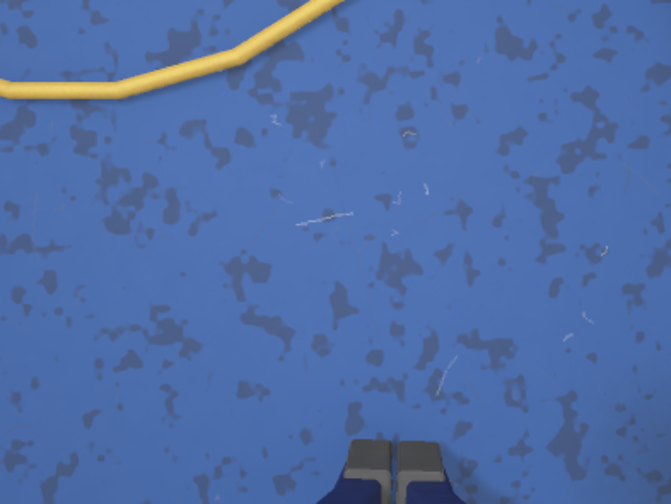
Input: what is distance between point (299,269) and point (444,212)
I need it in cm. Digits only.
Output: 3.1
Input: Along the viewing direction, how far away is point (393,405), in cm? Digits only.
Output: 14.3
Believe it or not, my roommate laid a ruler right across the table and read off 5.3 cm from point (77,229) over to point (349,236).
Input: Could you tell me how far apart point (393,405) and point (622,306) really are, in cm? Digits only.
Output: 4.9
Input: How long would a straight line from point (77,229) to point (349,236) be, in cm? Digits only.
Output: 5.3
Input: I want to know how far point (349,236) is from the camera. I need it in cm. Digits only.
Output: 13.7
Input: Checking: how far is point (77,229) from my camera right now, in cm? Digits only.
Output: 14.1
